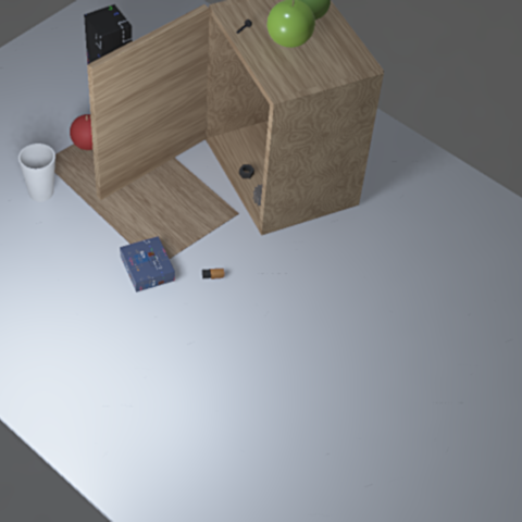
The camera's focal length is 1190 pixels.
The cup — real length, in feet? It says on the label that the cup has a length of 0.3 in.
That 0.3 in doesn't fit this picture. I'd estimate 0.3 feet.
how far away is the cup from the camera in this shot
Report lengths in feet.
Its depth is about 7.1 feet.
